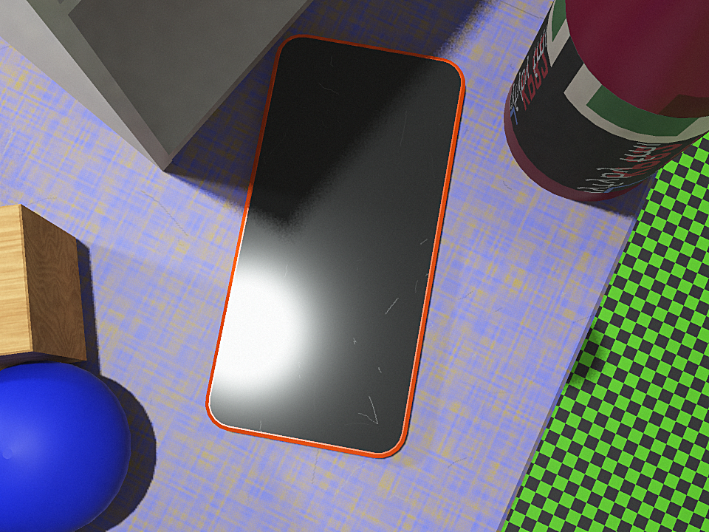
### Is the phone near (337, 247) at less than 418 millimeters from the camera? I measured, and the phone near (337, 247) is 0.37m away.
yes

